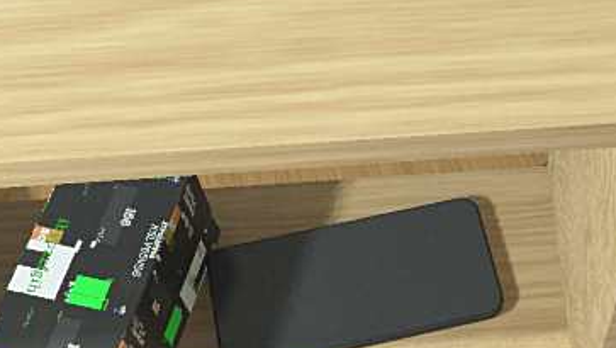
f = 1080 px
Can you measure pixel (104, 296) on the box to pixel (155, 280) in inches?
1 inch
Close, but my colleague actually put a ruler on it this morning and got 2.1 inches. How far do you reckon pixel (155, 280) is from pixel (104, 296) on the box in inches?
2.1 inches
